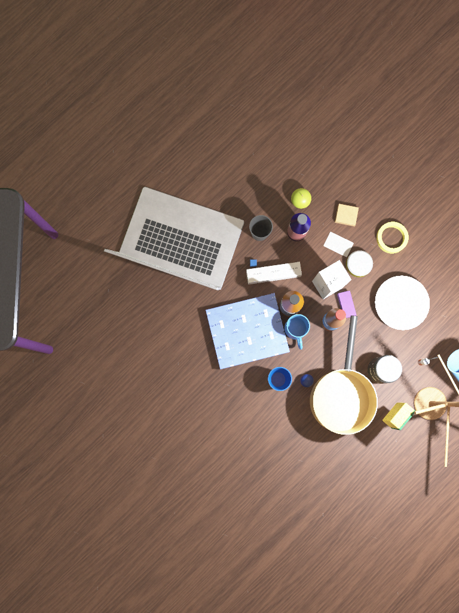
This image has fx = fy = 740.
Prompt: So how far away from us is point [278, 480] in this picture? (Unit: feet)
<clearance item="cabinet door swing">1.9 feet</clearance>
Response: 7.8 feet

